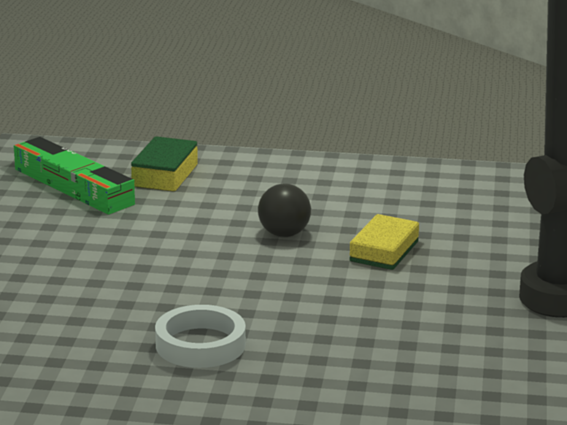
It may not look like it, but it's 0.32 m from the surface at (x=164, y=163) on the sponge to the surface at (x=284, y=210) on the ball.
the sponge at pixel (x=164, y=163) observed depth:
3.11 m.
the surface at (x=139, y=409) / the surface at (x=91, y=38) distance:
4.55 m.
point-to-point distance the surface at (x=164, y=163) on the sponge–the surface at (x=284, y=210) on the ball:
0.32 m.
